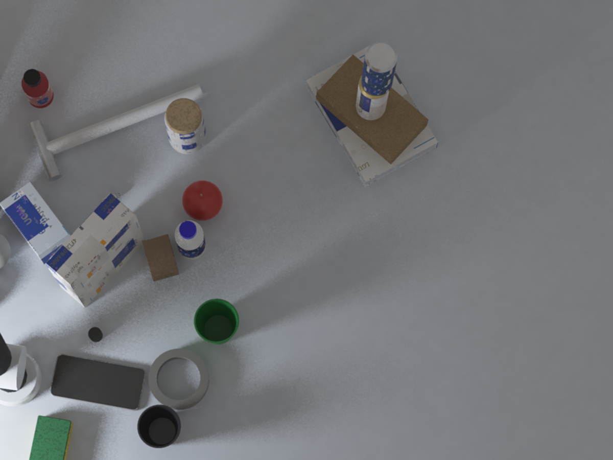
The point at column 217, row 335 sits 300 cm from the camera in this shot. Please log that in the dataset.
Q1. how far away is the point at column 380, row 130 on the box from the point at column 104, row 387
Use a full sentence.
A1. As the crow flies, the point at column 380, row 130 on the box to the point at column 104, row 387 is 67 cm.

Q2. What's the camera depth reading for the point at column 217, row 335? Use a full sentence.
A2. In camera coordinates, the point at column 217, row 335 has a depth of 300 cm.

